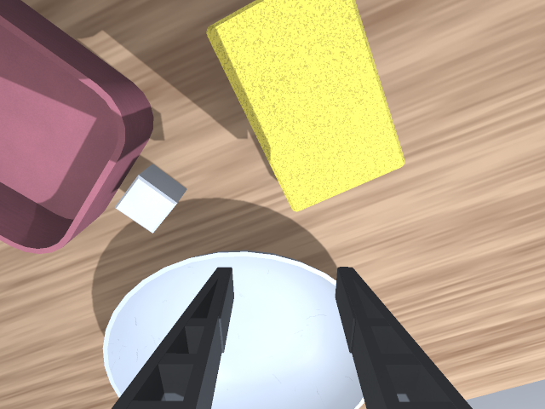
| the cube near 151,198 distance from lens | 7.3in. |
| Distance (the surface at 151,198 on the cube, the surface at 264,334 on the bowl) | 5.9in. |
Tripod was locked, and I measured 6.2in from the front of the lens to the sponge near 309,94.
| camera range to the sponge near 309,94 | 6.2in. |
